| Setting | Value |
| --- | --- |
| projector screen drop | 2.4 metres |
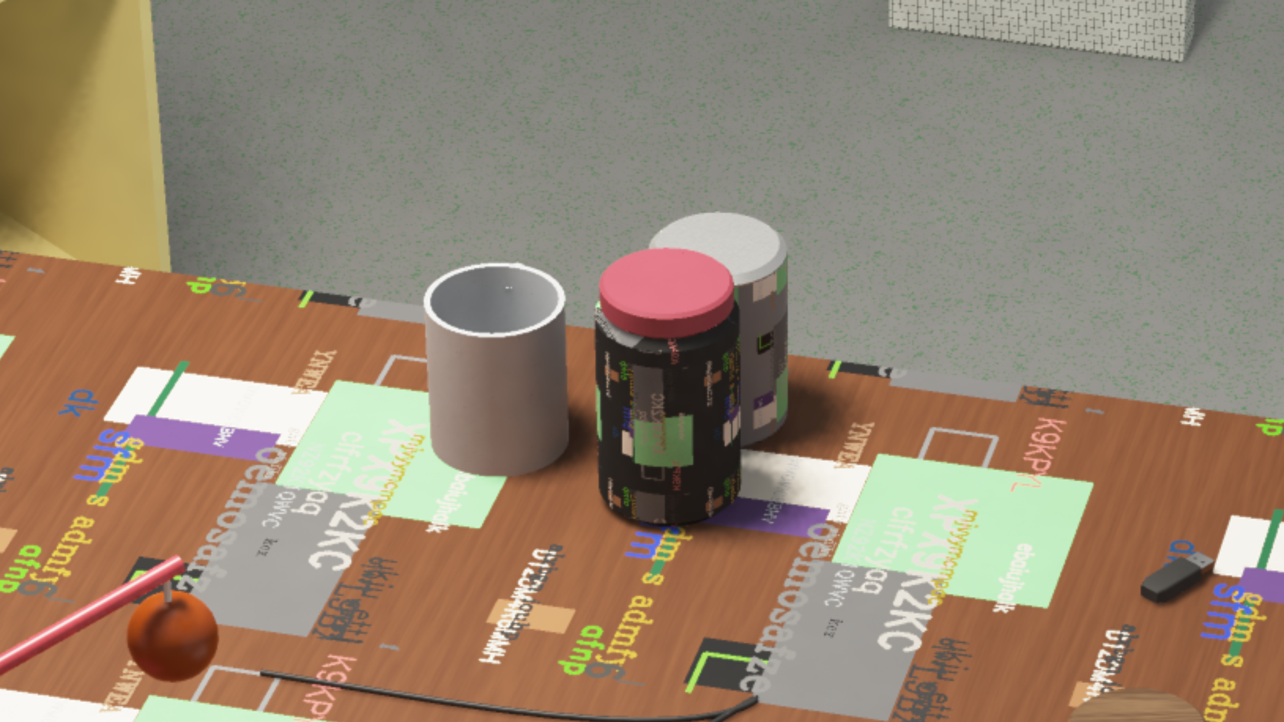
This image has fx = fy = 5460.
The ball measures 0.04 metres across.
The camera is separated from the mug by 2.88 metres.
